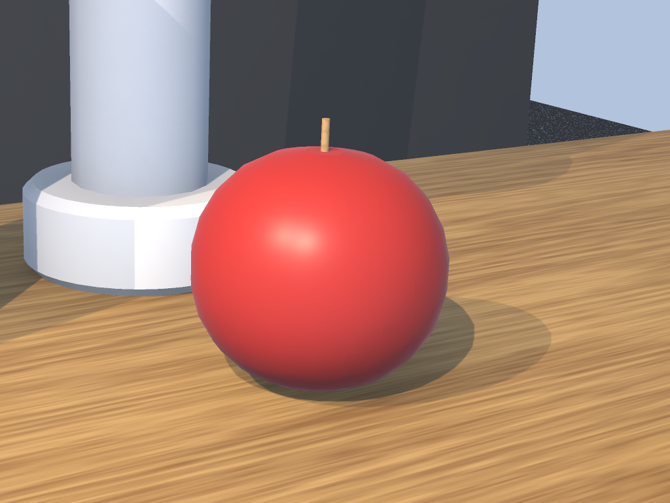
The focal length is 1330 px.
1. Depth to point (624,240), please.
61.2 centimeters
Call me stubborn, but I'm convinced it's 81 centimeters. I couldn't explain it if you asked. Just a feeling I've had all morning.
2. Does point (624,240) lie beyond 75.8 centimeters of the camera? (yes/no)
no
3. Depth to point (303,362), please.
39.7 centimeters
